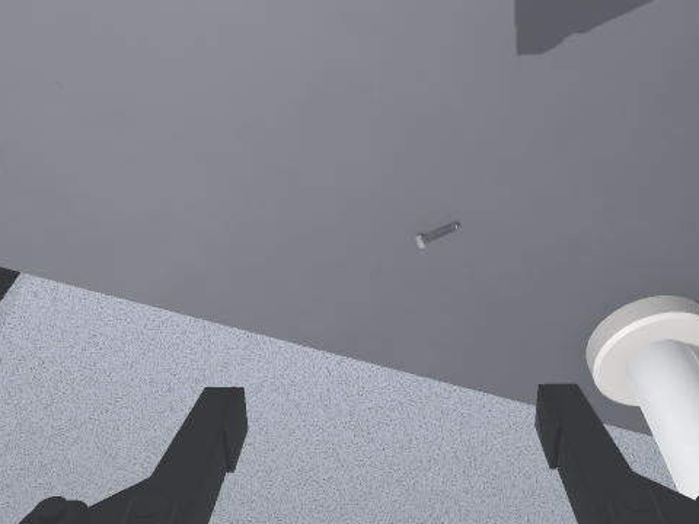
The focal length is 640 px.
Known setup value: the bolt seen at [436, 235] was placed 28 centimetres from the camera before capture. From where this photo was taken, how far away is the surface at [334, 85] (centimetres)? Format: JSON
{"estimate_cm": 24.6}

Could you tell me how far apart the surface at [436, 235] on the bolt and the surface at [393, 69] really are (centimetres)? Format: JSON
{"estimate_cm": 7.5}

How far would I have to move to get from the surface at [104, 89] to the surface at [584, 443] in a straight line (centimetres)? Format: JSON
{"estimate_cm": 22.5}

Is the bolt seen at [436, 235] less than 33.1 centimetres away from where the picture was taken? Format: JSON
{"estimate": true}

